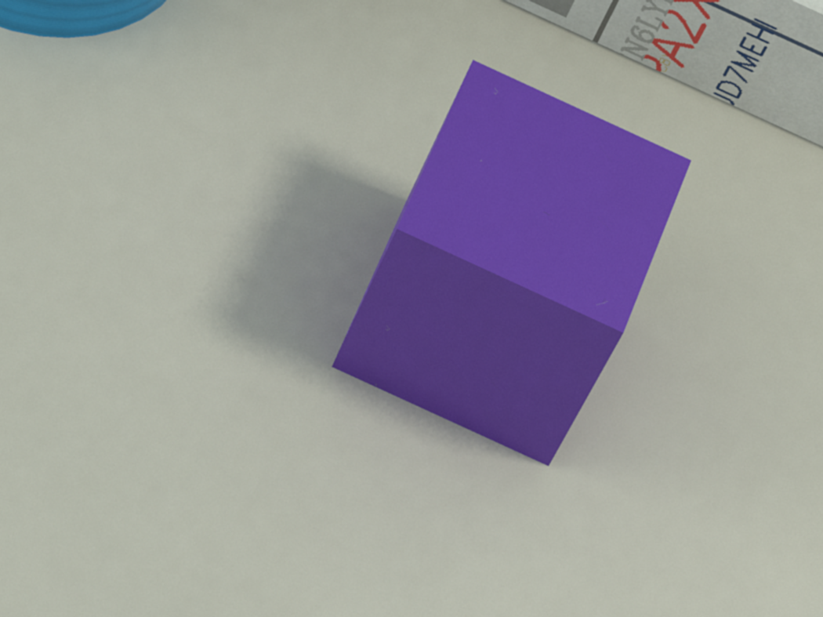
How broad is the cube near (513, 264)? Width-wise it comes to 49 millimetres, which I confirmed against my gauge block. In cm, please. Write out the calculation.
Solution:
Real span ≈ 4.9 cm (as stated)
There's nothing to calculate: the width is 4.9 cm.
